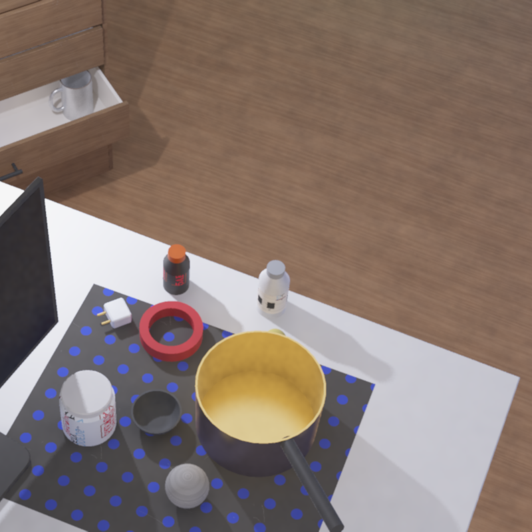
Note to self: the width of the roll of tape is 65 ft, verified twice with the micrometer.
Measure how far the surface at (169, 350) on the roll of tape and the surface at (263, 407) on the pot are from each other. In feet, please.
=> 0.6 ft
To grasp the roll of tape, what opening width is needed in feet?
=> It looks closer to 0.3 ft, so I'd double-check that 65 ft.
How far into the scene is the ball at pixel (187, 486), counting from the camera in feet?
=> Roughly 6.1 ft from the viewpoint.
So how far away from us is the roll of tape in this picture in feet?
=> 6.7 ft, roughly.
